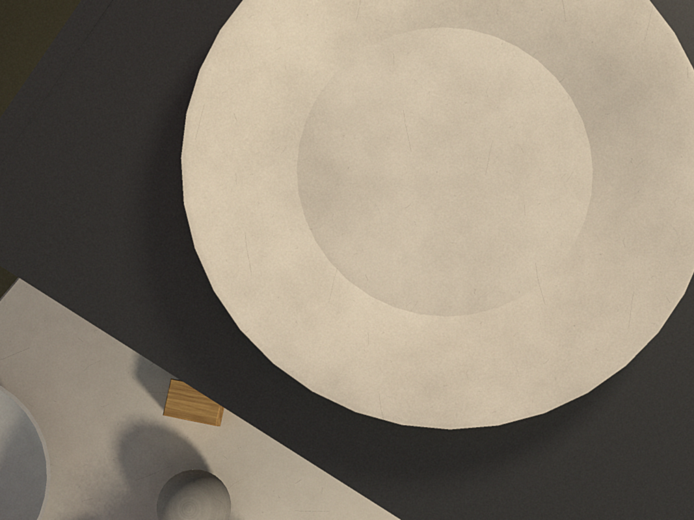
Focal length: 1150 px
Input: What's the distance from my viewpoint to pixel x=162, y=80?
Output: Roughly 54.2 cm
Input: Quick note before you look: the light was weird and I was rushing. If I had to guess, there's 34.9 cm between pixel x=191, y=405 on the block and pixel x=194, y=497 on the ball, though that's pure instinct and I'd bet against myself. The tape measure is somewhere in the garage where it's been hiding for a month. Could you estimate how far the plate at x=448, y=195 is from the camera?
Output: Roughly 53 cm
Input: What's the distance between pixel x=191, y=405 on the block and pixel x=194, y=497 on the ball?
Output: Roughly 7.3 cm
